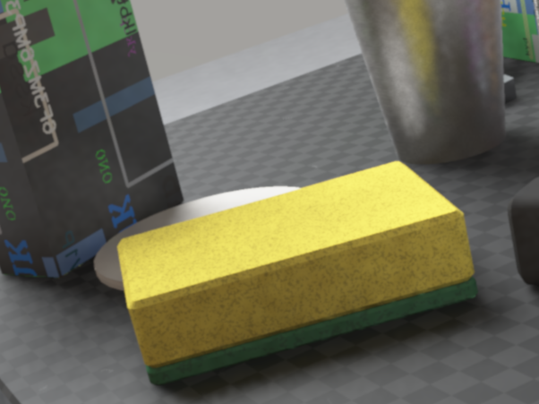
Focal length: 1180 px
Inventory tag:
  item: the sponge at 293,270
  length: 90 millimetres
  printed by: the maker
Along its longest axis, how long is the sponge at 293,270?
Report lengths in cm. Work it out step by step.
True size ≈ 9.0 cm (as stated)
No estimate is needed, so the answer is 9.0 cm.
